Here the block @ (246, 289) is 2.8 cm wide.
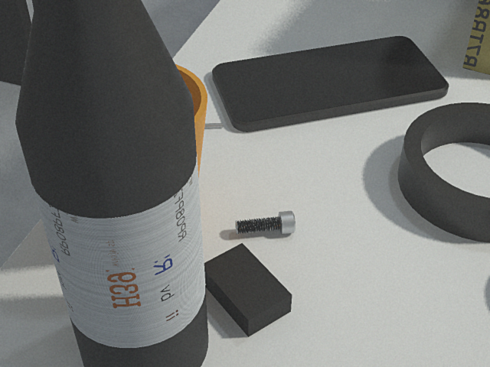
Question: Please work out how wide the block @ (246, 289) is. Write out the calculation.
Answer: Actual span = 2.8 cm (as stated)
So the width is 2.8 cm.
